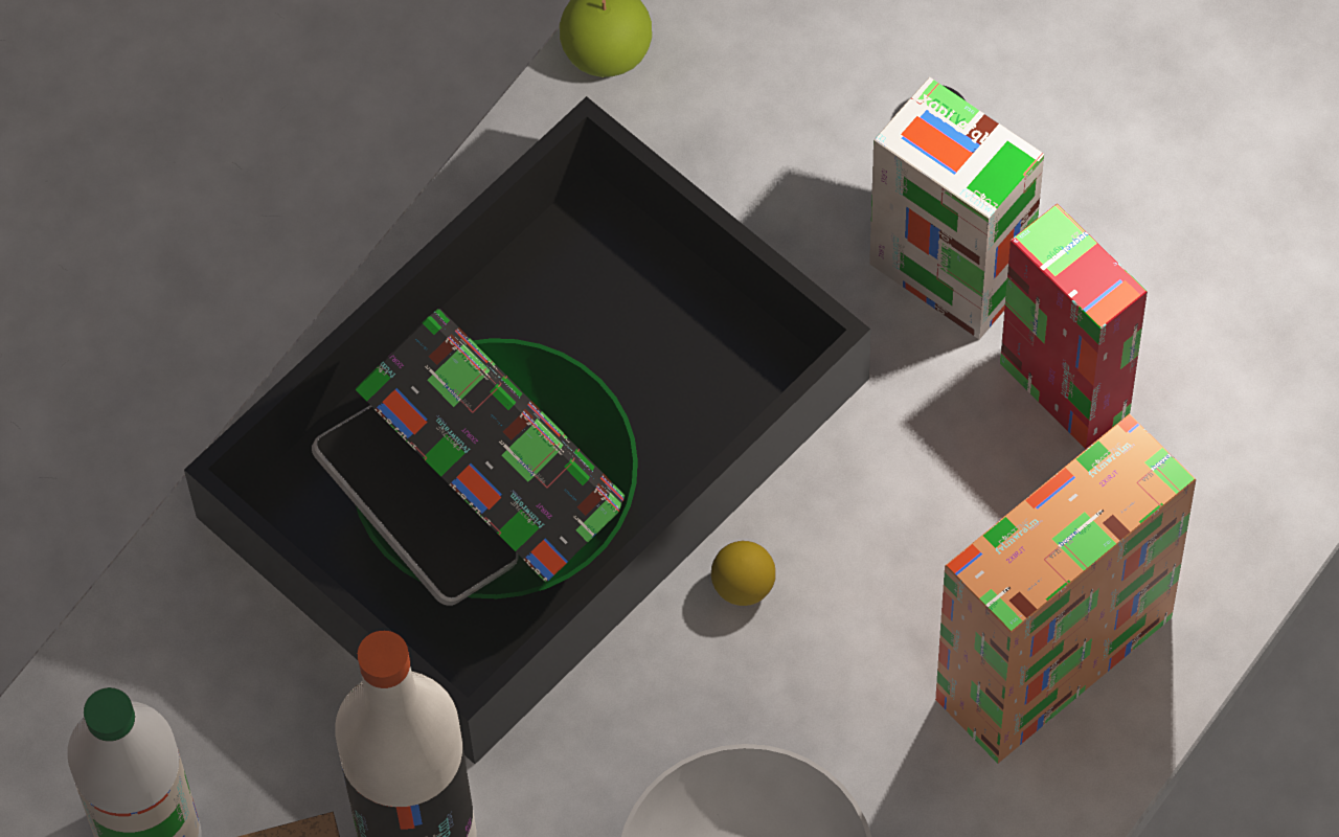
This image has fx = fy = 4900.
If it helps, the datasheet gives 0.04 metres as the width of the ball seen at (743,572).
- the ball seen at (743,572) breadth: 0.04 metres
